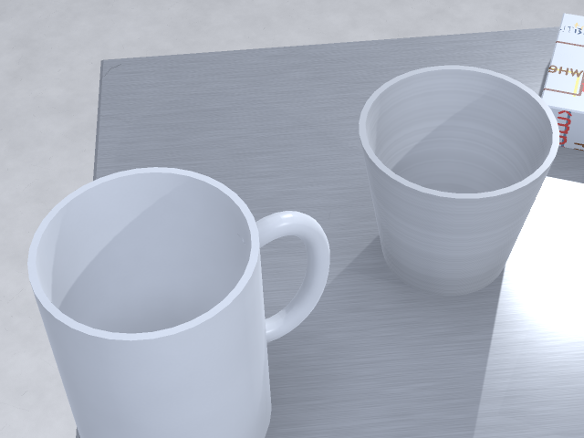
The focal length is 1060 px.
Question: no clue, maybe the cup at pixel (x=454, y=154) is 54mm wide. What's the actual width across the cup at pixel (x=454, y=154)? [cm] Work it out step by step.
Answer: Distance ≈ 47.3 cm
Edges: (359, 135), (528, 213)
Size in pixels = √((528 − 359)² + (213 − 135)²) = 186 px
Real size = distance × size in pixels ÷ focal length = 47.3 × 186 ÷ 1060 = 8.3 cm
